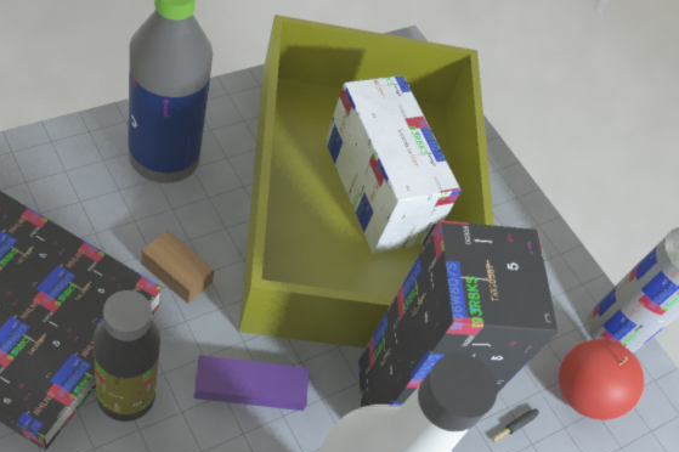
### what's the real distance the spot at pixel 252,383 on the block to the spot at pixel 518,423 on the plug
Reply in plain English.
approx 223 mm

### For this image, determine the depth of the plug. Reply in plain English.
Its depth is about 679 mm.

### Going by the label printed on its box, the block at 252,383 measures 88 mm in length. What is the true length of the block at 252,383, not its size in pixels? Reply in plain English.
88 mm.

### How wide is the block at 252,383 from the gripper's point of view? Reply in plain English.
33 mm wide.

